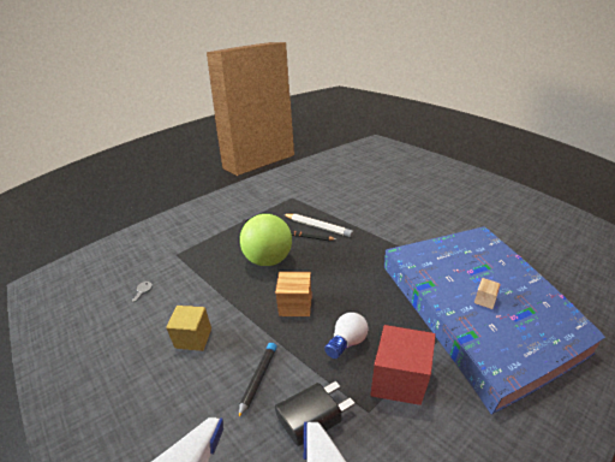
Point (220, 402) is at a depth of 32 cm.
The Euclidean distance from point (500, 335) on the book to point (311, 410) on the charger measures 19.8 cm.
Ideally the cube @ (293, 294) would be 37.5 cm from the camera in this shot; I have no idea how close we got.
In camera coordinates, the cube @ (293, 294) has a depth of 39.5 cm.
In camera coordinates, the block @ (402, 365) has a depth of 29.1 cm.
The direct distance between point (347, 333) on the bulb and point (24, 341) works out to 40.8 cm.
